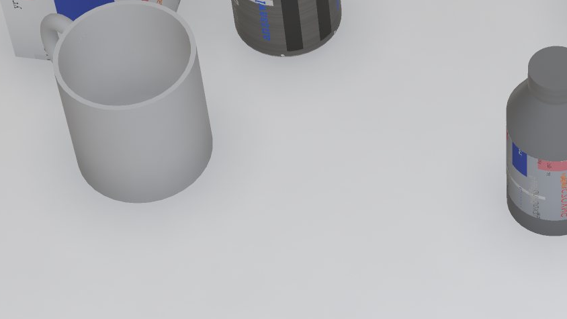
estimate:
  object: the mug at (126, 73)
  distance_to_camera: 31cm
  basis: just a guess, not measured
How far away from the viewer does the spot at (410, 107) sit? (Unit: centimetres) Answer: 126.8 cm.
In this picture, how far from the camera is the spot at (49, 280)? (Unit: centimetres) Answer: 121.3 cm.
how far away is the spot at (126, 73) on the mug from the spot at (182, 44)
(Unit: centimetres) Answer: 5.6 cm.
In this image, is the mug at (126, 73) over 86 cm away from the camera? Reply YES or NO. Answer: YES.
